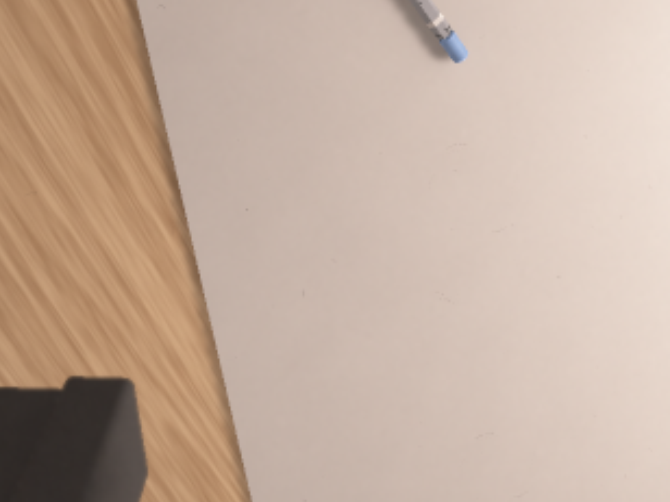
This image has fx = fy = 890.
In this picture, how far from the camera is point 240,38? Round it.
The depth is 34 centimeters.
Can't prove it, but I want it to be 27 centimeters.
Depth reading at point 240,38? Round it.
Roughly 34 centimeters.
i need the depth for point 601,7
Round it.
Depth: 37 centimeters.
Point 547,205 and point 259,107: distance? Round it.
It comes to 14 centimeters.
